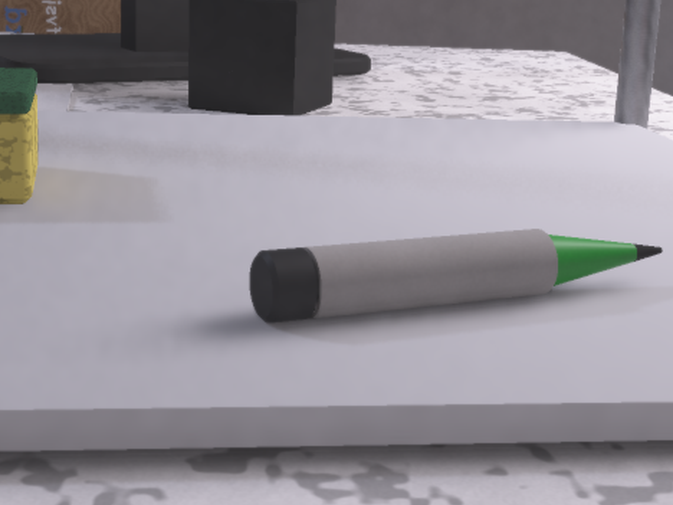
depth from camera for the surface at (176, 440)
~198 millimeters

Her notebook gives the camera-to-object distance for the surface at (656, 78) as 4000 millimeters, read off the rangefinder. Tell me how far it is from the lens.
4000 millimeters

